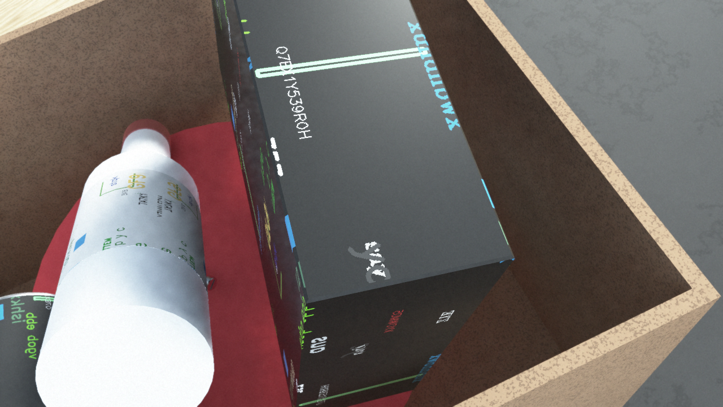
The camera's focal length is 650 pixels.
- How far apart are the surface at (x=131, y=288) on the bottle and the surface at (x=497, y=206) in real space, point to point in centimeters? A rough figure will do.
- About 27 cm.
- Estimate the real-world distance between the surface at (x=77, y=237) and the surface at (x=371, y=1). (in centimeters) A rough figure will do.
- About 16 cm.
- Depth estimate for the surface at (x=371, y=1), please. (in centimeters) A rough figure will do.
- About 21 cm.
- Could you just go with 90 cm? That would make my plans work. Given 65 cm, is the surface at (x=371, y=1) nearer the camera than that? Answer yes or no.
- Yes.
